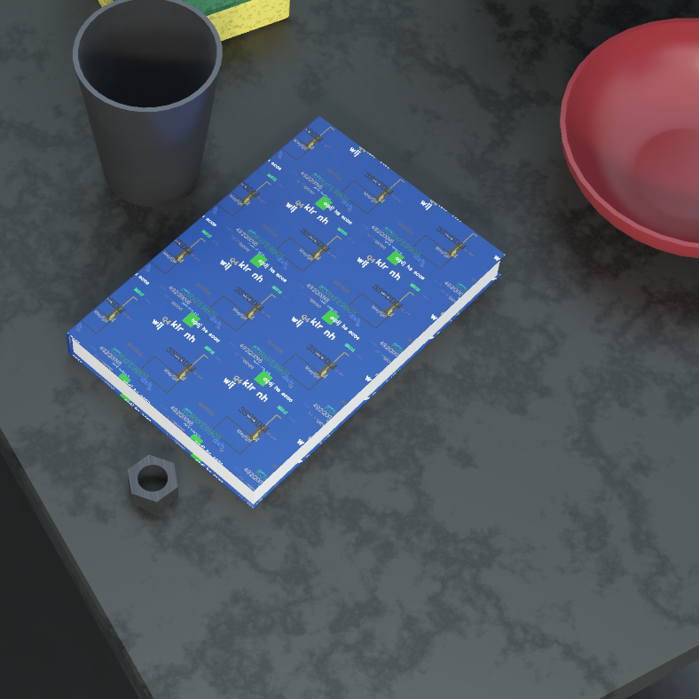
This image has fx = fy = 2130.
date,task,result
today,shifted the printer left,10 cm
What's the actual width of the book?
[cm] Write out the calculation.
Depth ≈ 121.5 cm
Opposite edges: (204, 215), (373, 395)
Apparent span = √((373 − 204)² + (395 − 215)²) = 247 px
Real span = depth × apparent span ÷ focal length = 121.5 × 247 ÷ 2130 = 14.1 cm
